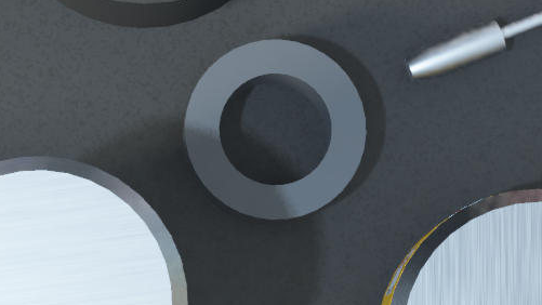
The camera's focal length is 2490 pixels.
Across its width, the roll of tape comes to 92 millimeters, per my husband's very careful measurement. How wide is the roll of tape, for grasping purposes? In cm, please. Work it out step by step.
Physical size ~ 9.2 cm (given)
No estimate is needed, so the answer is 9.2 cm.
